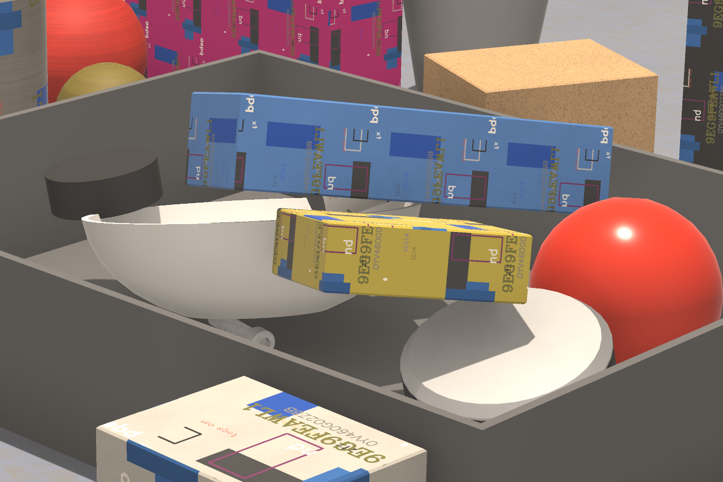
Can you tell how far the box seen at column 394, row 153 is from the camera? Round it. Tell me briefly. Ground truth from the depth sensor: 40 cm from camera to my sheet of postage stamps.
111 cm, roughly.

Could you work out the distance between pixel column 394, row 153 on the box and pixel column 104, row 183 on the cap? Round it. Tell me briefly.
Just about 15 cm.

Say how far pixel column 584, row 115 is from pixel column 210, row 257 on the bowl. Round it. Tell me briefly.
Approximately 27 cm.

